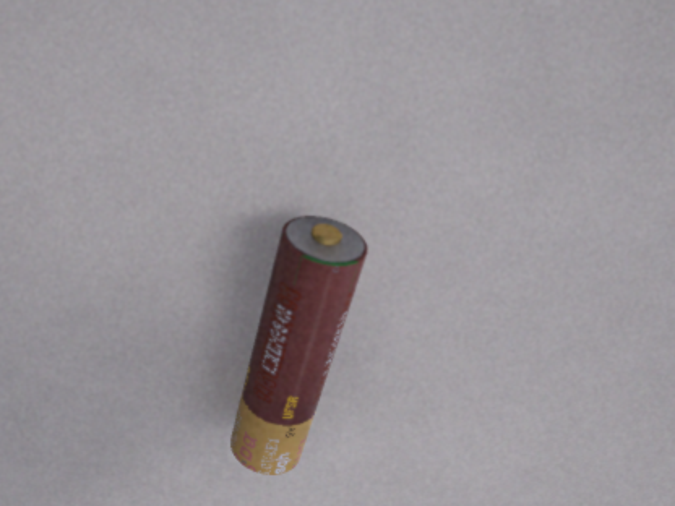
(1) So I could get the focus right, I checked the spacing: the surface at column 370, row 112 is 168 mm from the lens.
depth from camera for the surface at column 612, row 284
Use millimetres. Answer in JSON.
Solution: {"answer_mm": 206}
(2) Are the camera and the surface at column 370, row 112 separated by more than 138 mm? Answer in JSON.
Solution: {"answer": true}
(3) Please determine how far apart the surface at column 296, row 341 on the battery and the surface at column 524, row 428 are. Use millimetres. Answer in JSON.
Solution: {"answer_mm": 90}
